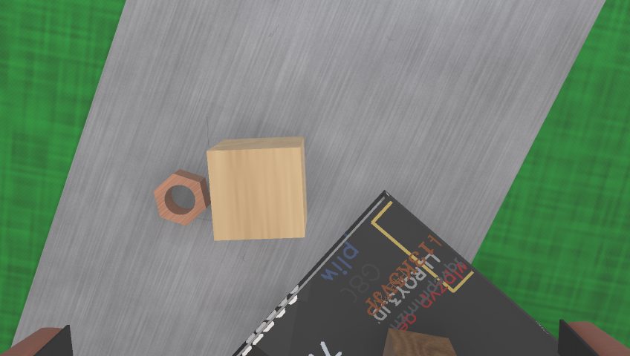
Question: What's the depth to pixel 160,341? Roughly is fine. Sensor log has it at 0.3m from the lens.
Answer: 0.3m

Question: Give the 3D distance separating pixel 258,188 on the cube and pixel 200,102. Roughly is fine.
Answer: 0.07m

